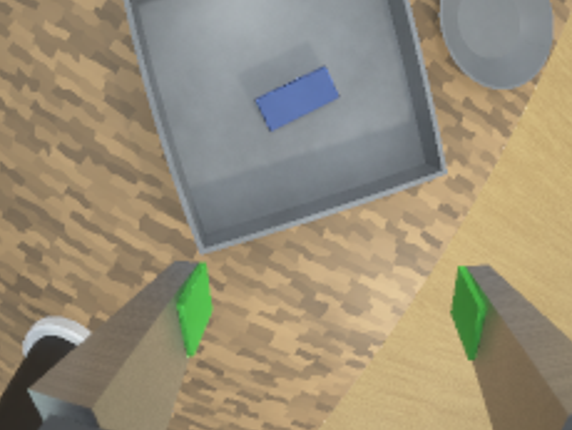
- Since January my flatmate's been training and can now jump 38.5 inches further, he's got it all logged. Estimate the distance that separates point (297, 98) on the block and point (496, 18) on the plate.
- roughly 8.8 inches
